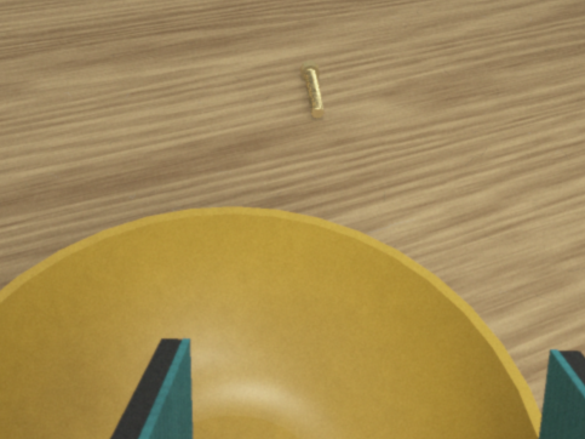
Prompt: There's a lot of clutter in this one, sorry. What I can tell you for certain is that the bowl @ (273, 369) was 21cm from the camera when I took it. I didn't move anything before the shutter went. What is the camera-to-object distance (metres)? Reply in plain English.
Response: From what you told me, 0.21 m.

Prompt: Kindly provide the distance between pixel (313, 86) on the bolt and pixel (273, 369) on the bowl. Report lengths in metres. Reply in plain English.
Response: It comes to 0.159 m.

